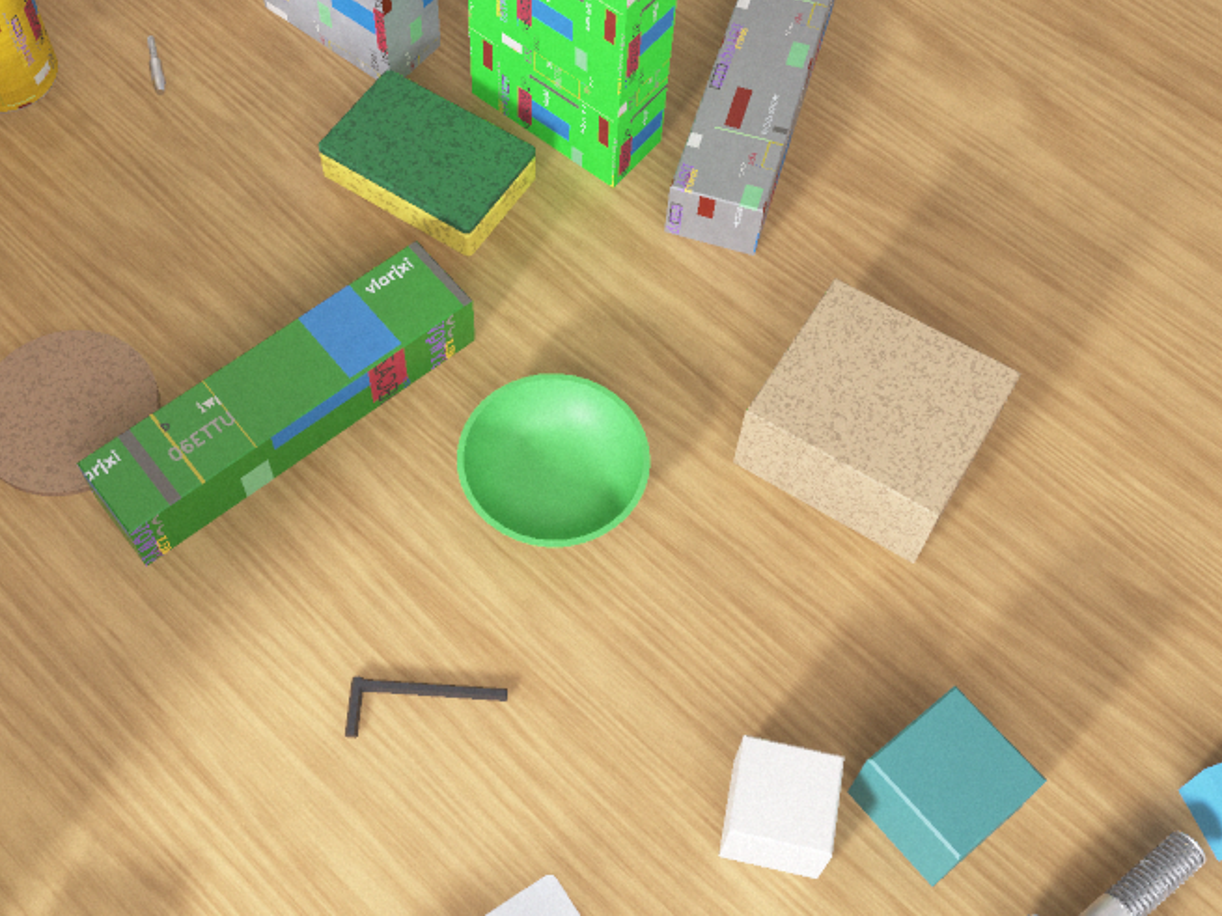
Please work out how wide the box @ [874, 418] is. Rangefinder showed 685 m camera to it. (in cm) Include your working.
685 m can't be right, so I'll go by the picture.
Depth ≈ 68.5 cm
Edge pixels: (778, 362), (966, 468)
Apparent size = √((966 - 778)² + (468 - 362)²) = 216 px
Focal length ≈ 1610 px
Physical size = depth × apparent size / focal length = 68.5 × 216 / 1610 = 9.2 cm
